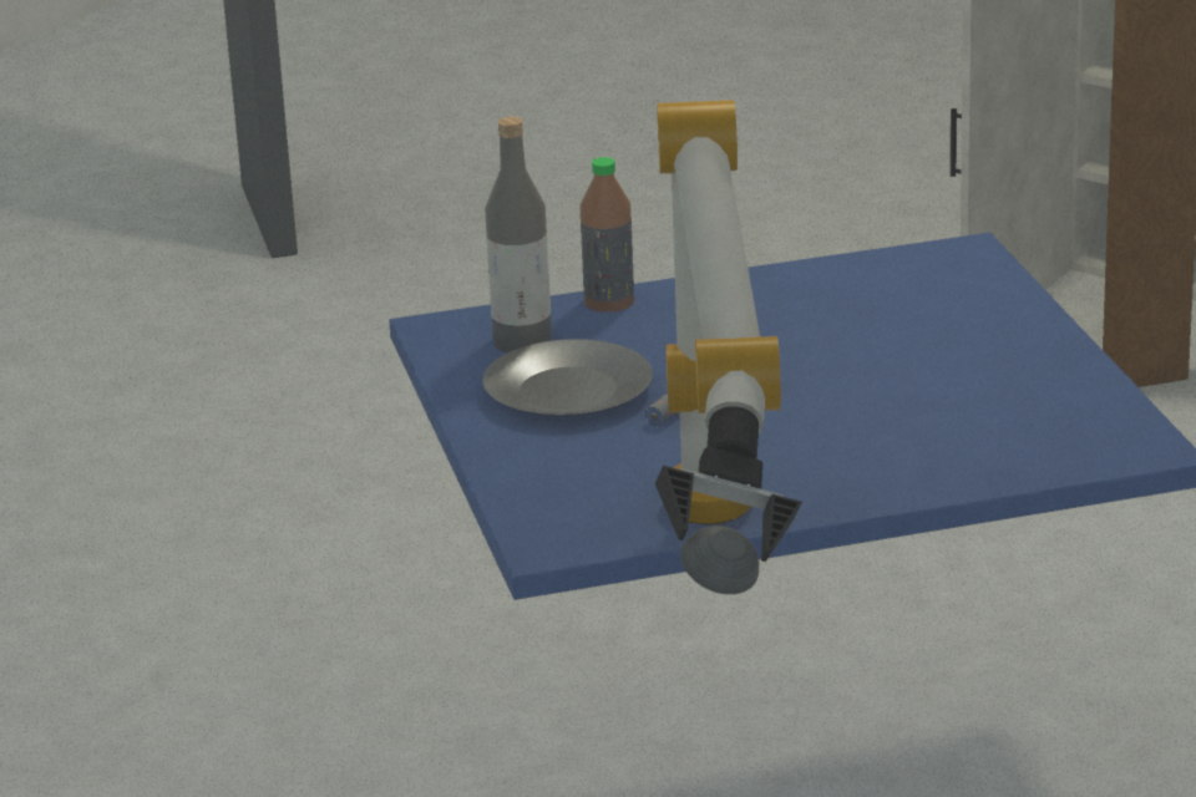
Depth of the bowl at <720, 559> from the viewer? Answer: 9.9ft, roughly.
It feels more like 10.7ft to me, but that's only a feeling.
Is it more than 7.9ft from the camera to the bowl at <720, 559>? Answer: yep
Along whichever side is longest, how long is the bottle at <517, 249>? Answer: Somewhere around 1ft.
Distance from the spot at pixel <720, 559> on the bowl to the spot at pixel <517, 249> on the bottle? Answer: About 3.1ft, straight-line.
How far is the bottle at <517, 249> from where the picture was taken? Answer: It's roughly 12.7ft from the lens.
